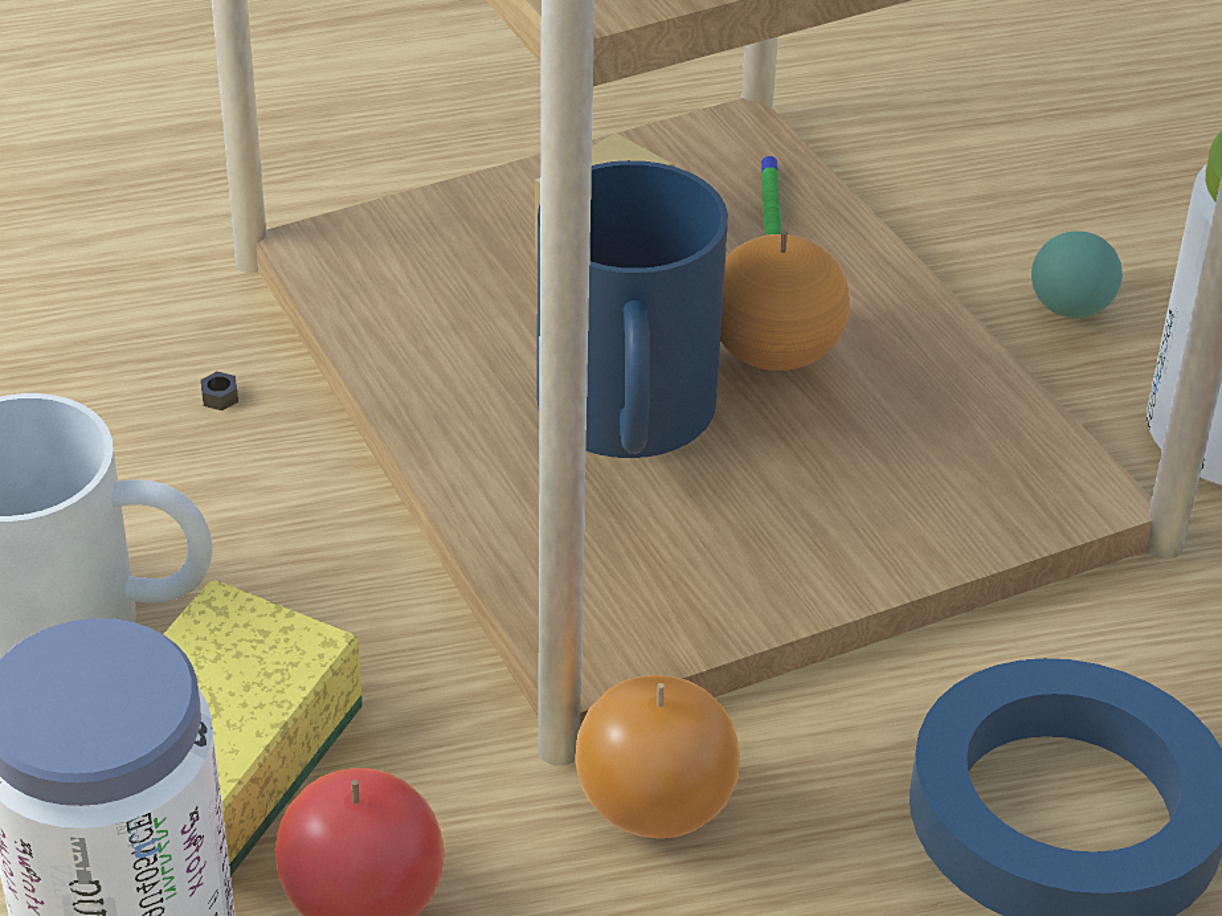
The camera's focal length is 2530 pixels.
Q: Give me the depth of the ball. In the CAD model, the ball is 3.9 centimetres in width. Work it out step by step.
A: Physical size = 3.9 cm, as given
Edges: (1032, 274), (1122, 274)
Size in the image = 1122 - 1032 = 90 px
Depth = focal length · physical size / size in the image = 2530 · 3.9 / 90 = 109.6 cm
